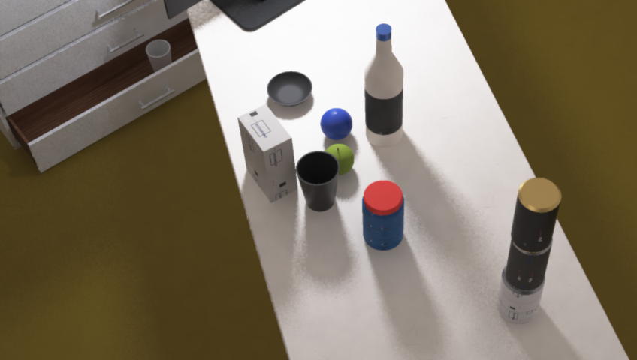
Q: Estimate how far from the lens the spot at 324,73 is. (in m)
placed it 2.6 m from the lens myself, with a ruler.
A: 2.6 m
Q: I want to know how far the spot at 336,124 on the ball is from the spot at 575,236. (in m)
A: ~1.11 m
